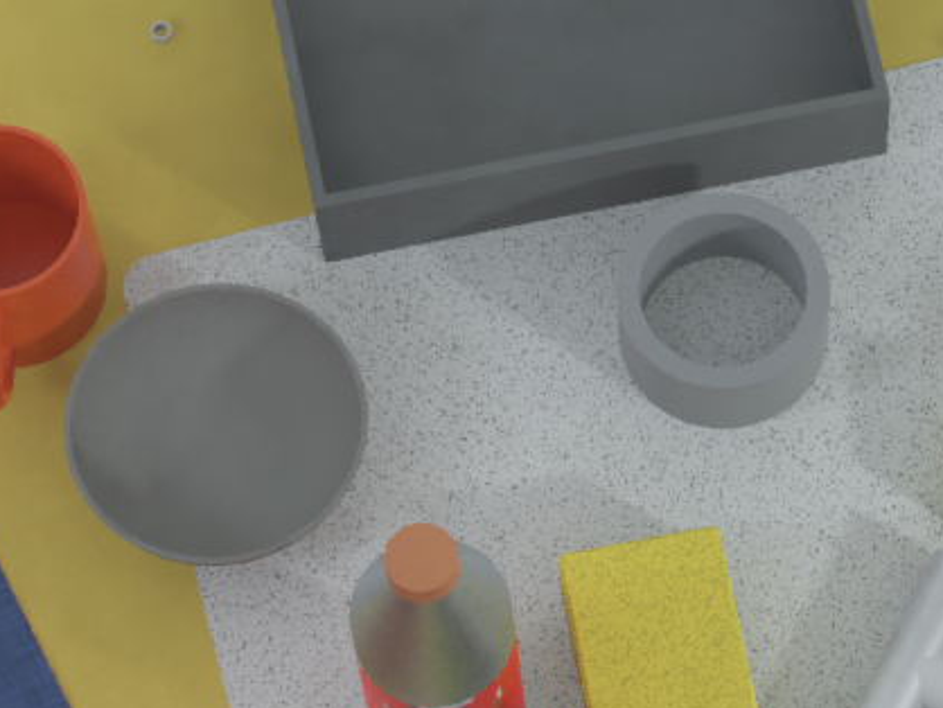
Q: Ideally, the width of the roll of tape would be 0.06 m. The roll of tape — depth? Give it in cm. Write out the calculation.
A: True size ≈ 9.4 cm
Edges: (619, 310), (829, 310)
Apparent size = 829 − 619 = 210 px
Focal length ≈ 4970 px
Depth = focal length × true size / apparent size = 4970 × 9.4 / 210 = 222.5 cm
